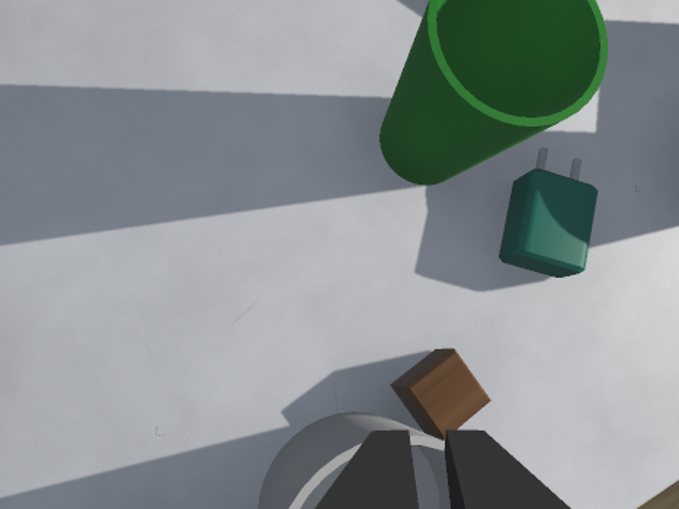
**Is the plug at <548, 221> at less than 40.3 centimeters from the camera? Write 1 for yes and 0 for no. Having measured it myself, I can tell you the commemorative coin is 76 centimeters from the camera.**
1.

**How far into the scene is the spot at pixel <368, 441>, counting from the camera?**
Roughly 9.7 centimeters.

